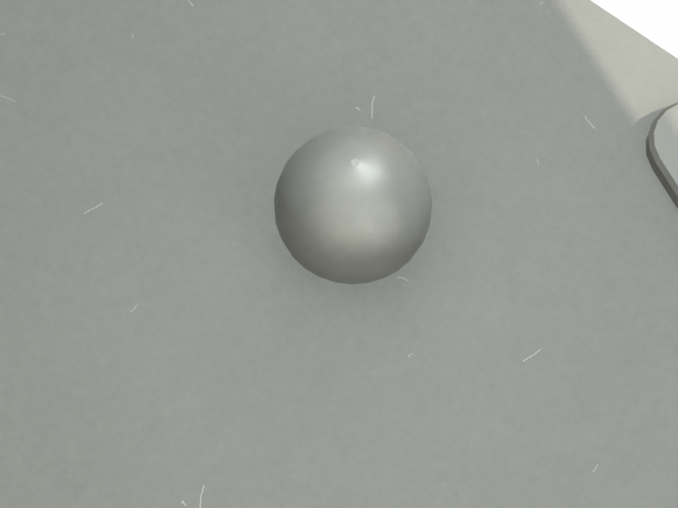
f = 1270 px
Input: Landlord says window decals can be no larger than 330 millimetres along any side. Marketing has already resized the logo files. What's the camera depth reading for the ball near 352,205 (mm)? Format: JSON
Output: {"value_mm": 501}
